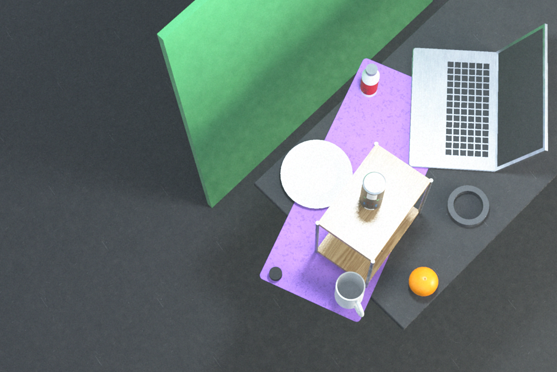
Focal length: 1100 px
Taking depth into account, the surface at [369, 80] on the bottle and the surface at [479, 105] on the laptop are 1 foot apart.
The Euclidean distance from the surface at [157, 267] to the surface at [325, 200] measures 3.3 feet.
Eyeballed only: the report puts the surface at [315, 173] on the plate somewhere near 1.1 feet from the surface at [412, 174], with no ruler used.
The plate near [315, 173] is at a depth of 9.4 feet.
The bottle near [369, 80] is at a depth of 9.3 feet.
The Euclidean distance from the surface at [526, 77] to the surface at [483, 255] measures 3.2 feet.
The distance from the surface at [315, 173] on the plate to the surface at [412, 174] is 1.2 feet.
